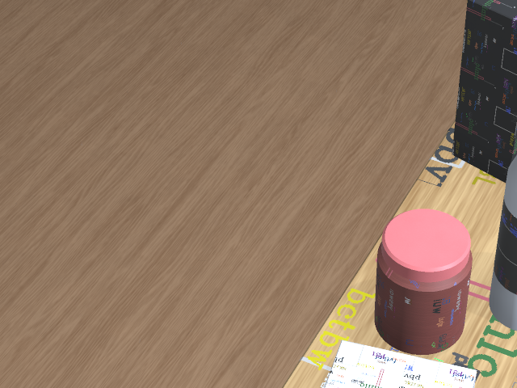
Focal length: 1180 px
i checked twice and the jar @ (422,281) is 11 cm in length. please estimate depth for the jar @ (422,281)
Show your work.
Actual span ≈ 11.0 cm (your figure)
Edges: (418, 354), (428, 209)
Apparent span = sqrt((428 - 418)^2 + (354 - 209)^2) = 145 px
Depth = focal length * actual span / apparent span = 1180 * 11.0 / 145 = 89.5 cm
